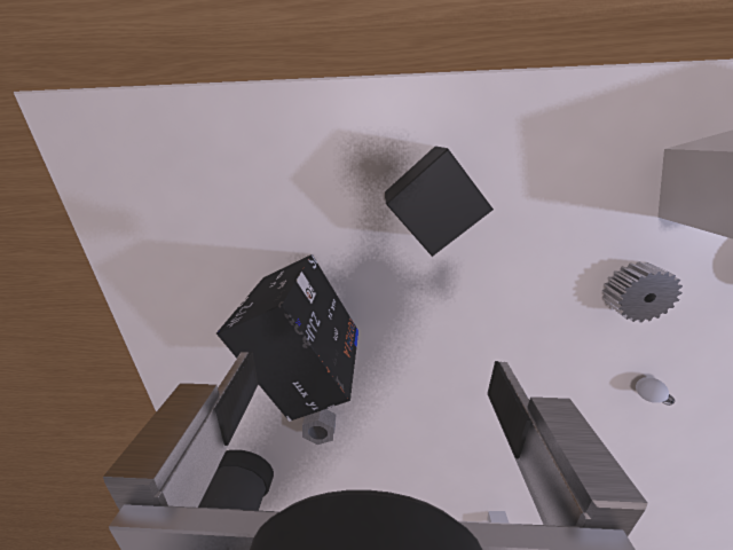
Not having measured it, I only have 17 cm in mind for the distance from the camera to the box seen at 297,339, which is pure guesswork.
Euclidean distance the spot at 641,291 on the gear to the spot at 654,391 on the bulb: 13 cm
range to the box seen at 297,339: 21.6 cm
